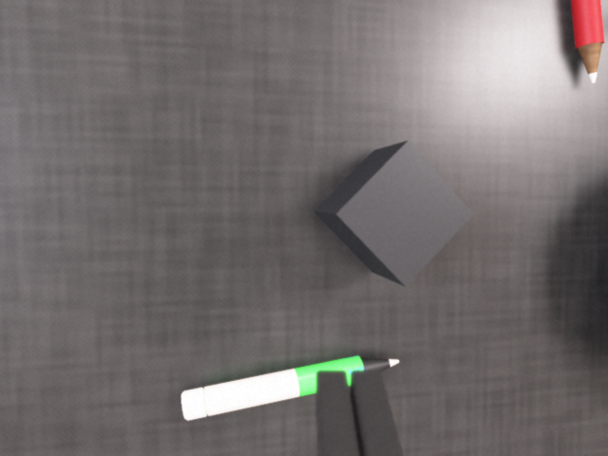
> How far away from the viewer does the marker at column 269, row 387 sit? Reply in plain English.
It's 211 mm away.
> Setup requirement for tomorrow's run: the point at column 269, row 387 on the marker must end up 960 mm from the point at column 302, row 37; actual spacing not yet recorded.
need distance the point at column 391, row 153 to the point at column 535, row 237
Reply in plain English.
Looks like 98 mm.
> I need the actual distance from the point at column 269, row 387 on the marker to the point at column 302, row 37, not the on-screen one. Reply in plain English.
approx 146 mm
